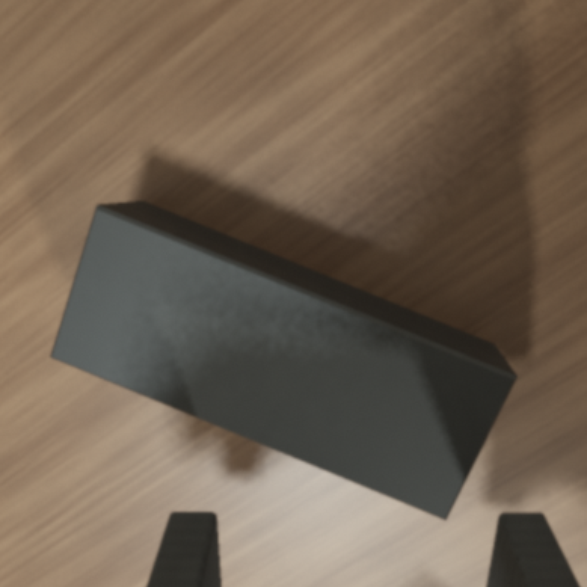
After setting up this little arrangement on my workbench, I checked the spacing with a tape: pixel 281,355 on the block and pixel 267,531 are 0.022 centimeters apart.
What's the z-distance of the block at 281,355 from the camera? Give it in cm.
The camera is 11.3 centimeters from the block at 281,355.
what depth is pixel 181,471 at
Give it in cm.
Somewhere near 14.9 centimeters.
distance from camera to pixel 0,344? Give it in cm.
It's about 14.9 centimeters away.
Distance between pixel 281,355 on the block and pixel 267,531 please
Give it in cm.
About 6.2 centimeters, going by the photo. Is 0.022 centimeters a typo?
